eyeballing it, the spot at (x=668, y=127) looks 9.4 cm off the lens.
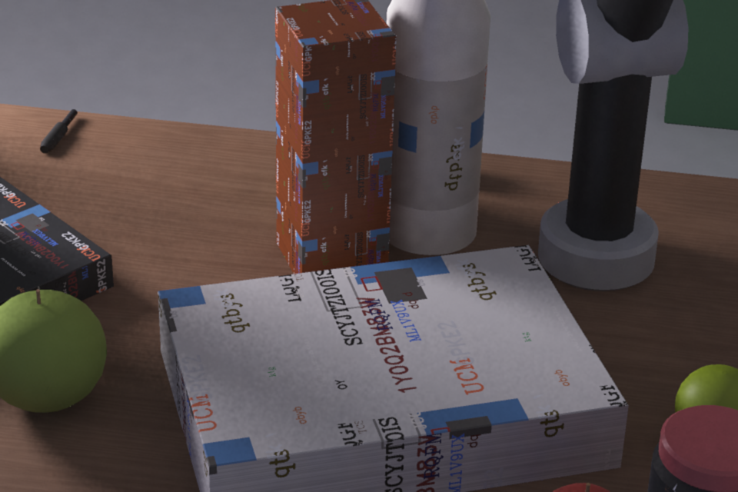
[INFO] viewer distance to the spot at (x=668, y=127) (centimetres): 315.2
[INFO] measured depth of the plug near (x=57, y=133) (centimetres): 150.6
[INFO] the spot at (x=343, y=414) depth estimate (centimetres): 112.4
